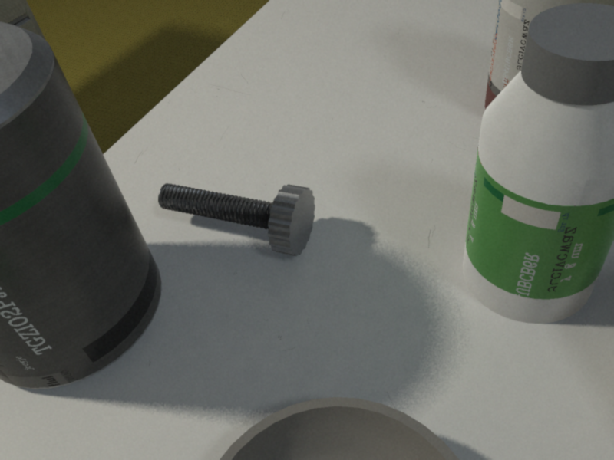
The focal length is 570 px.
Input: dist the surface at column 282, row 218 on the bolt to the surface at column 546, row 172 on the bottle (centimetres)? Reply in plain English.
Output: I'd say 10.1 centimetres.
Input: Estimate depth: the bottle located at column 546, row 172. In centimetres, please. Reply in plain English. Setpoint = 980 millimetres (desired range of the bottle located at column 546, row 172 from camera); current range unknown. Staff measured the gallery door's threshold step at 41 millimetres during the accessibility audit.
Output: Roughly 15.7 centimetres from the viewpoint.
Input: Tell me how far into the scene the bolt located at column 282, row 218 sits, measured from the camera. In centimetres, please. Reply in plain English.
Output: I'd say 22.3 centimetres.
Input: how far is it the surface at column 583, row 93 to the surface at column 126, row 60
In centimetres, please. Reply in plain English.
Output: The distance is about 184.8 centimetres.
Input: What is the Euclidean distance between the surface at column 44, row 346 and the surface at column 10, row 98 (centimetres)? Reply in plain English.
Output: They're about 8.5 centimetres apart.
